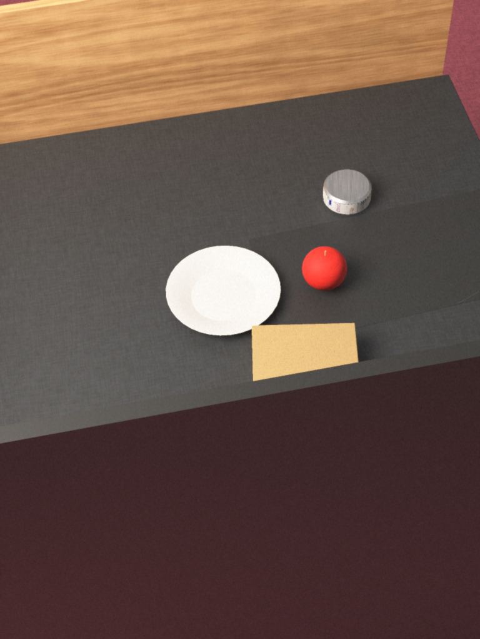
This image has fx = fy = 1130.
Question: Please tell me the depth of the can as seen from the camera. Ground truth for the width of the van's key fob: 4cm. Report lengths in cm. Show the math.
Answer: Physical size ~ 8.3 cm
Edge pixels: (323, 191), (370, 191)
Size in the image = 370 - 323 = 47 px
Distance = focal length * physical size / size in the image = 1130 * 8.3 / 47 = 199.6 cm
